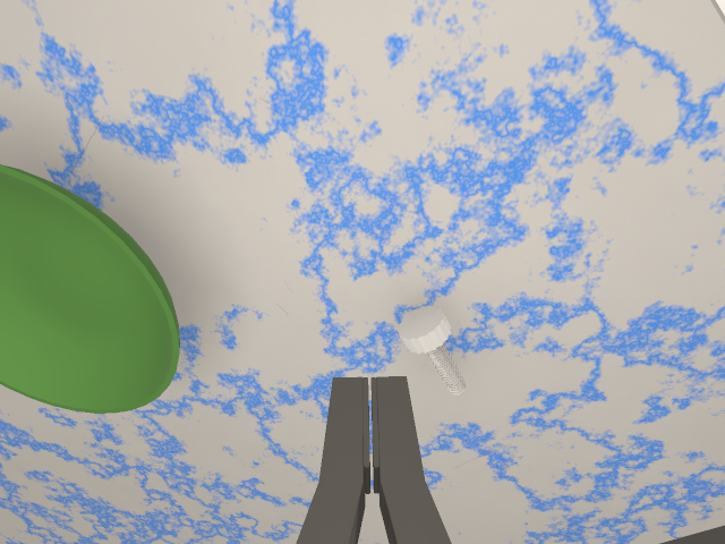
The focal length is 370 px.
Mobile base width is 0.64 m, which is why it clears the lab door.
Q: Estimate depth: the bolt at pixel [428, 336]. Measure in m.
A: 0.167 m
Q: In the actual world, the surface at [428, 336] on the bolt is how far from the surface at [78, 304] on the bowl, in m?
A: 0.195 m
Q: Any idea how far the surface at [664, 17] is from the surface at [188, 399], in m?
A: 0.3 m
